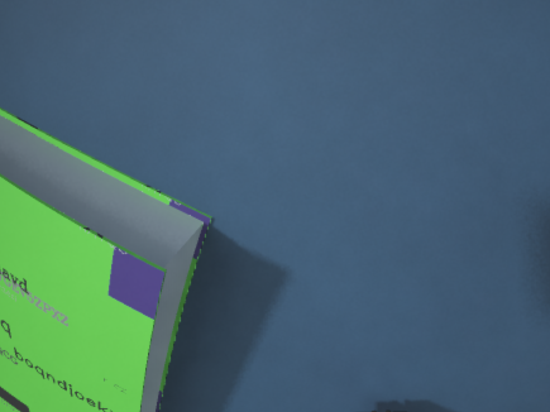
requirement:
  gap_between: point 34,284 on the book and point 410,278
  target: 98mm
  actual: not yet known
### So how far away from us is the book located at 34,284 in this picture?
85mm.

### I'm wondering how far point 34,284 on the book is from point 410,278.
103mm.

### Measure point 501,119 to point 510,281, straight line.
47mm.

